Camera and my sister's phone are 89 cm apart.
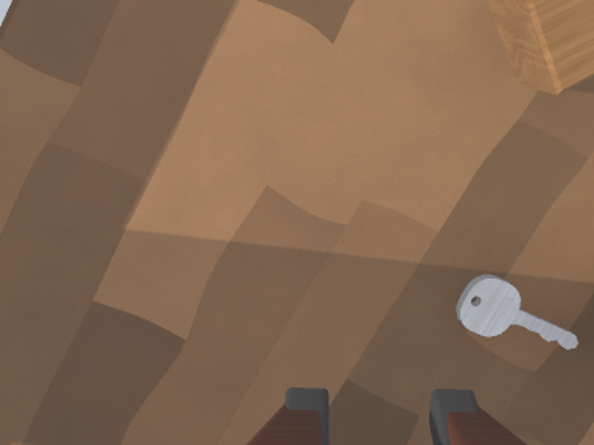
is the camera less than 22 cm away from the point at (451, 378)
nope
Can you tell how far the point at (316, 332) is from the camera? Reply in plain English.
The camera depth at the point at (316, 332) is 28 cm.
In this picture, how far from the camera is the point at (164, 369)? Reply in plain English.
The point at (164, 369) sits 28 cm from the camera.
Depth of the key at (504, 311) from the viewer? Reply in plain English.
The distance from the camera to the key at (504, 311) is 29 cm.
